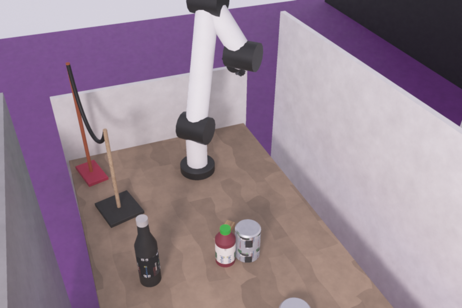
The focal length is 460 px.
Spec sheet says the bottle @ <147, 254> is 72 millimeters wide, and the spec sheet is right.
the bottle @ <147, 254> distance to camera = 1464 millimeters
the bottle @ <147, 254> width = 72 millimeters
